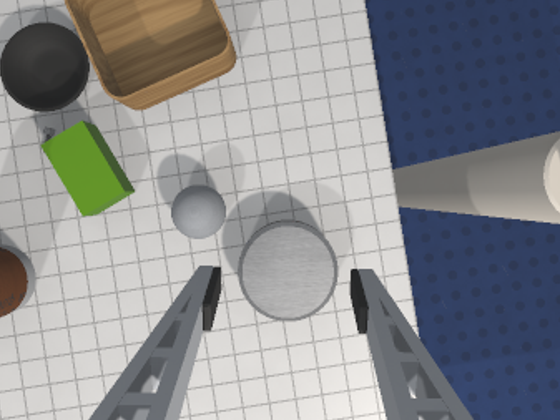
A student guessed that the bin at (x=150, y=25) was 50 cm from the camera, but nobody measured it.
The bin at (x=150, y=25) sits 45.2 cm from the camera.
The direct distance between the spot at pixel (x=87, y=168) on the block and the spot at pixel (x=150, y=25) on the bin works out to 14.2 cm.
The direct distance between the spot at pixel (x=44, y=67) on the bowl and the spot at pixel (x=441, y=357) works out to 124.6 cm.
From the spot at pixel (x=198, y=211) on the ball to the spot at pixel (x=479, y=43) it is 120.5 cm.
